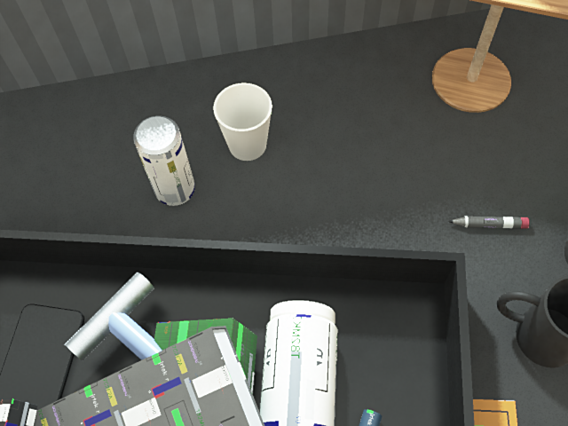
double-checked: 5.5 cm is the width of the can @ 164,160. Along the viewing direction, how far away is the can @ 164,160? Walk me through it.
Real size: about 5.5 cm (as stated)
Edges: (144, 167), (186, 154)
Apparent size = sqrt((186 - 144)^2 + (167 - 154)^2) = 44 px
Focal length: about 690 px
Distance from the camera = focal length * real size / apparent size = 690 * 5.5 / 44 = 86.2 cm
